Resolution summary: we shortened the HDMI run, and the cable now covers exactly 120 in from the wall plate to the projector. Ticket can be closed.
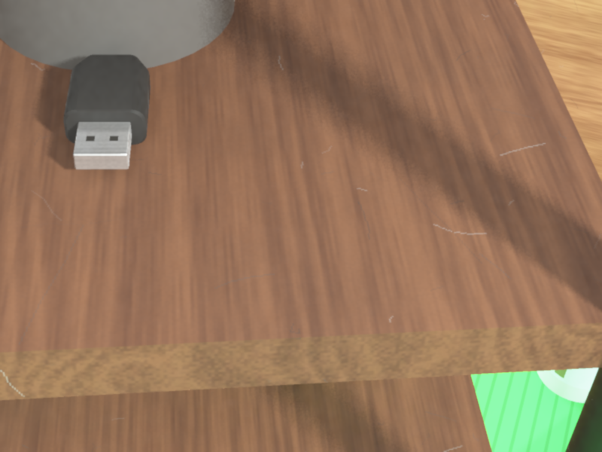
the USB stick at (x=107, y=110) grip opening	0.7 in.
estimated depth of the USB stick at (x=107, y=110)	9.1 in.
